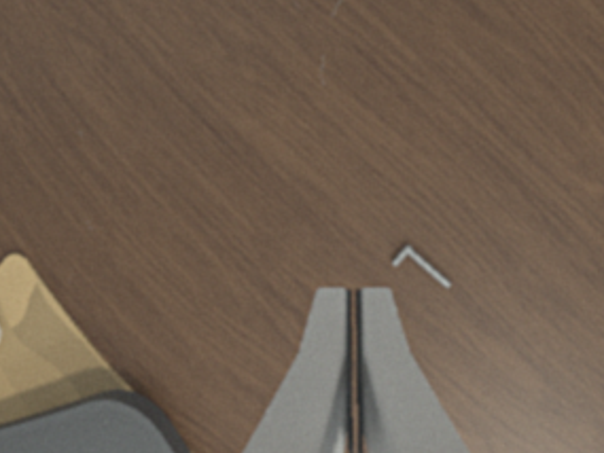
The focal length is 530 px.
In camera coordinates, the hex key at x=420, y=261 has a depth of 11.3 in.
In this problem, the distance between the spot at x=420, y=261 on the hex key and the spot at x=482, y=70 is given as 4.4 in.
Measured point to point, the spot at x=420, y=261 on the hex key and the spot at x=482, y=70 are 4.4 in apart.
